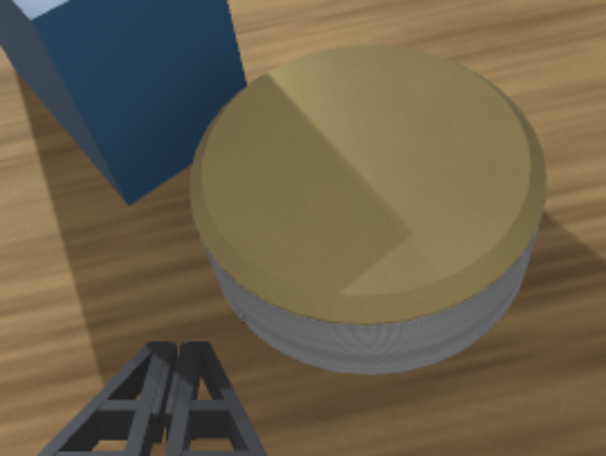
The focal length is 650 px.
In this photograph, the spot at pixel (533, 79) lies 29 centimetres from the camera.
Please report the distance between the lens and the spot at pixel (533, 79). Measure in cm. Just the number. 29
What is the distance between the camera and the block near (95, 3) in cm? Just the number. 20.3
